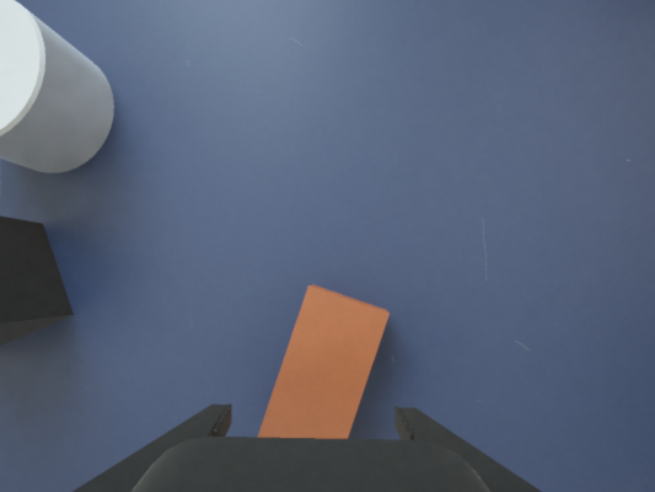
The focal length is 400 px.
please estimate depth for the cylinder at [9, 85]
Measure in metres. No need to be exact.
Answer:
0.15
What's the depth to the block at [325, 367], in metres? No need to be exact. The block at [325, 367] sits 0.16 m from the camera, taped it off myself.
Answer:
0.16
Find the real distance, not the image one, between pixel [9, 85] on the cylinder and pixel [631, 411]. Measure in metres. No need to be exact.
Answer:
0.28
